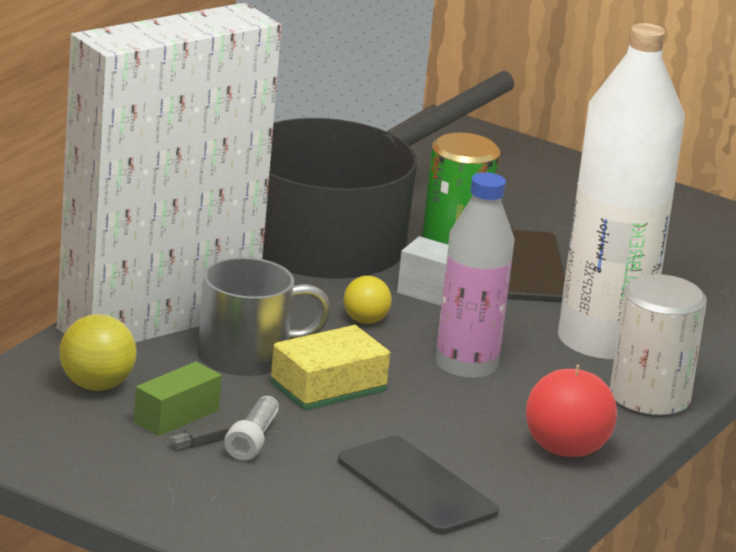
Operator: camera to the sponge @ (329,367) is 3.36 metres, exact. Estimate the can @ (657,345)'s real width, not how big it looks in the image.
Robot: 0.09 metres
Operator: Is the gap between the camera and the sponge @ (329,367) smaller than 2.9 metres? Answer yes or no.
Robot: no
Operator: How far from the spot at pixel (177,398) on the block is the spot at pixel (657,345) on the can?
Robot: 0.56 metres
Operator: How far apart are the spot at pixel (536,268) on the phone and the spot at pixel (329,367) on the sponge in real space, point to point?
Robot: 0.47 metres
